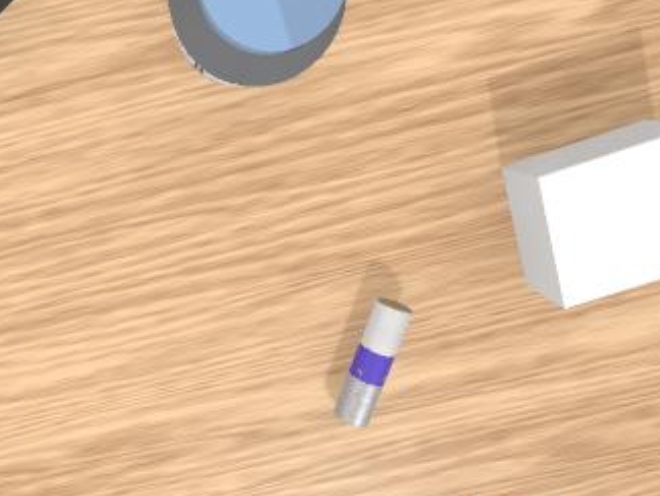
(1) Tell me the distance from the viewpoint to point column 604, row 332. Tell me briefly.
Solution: The depth is 292 mm.
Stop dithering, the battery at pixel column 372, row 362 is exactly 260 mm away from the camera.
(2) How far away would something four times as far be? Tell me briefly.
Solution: That would be 1040 mm.
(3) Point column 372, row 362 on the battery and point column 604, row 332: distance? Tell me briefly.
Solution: Straight line: 98 mm.
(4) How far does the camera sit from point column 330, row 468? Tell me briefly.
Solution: It's 284 mm away.
